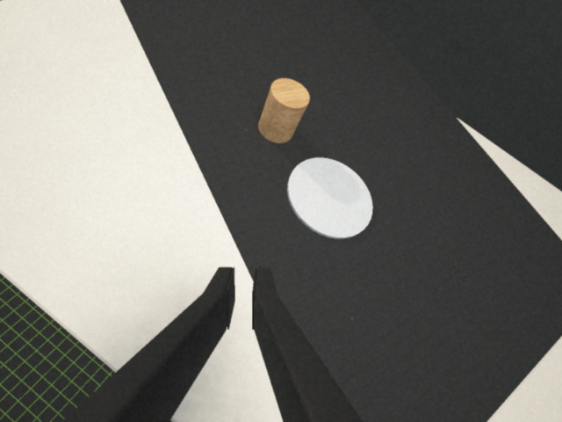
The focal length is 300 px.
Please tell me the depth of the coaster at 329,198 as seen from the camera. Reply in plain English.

In camera coordinates, the coaster at 329,198 has a depth of 341 millimeters.

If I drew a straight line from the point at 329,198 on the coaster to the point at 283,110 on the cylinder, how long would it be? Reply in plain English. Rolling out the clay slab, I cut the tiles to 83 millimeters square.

Taking depth into account, the point at 329,198 on the coaster and the point at 283,110 on the cylinder are 109 millimeters apart.

